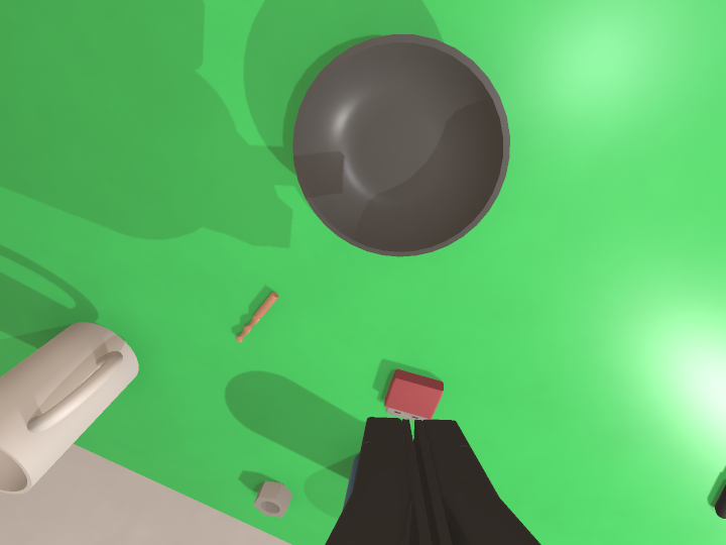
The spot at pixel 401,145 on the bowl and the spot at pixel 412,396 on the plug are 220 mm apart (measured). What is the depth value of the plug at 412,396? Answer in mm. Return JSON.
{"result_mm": 351}
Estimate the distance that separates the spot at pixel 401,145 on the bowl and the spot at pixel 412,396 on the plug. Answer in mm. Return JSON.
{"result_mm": 220}
